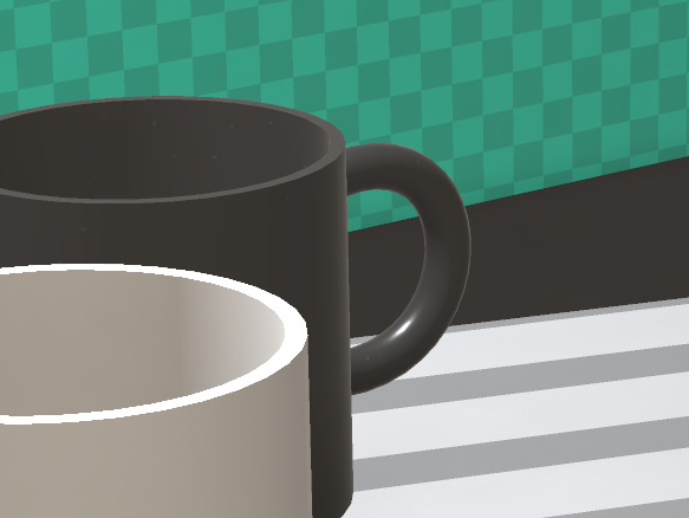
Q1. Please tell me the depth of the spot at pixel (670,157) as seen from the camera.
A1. 446.9 cm

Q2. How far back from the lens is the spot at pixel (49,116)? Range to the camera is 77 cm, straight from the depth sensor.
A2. 77 cm

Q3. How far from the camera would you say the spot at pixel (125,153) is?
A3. 77.8 cm

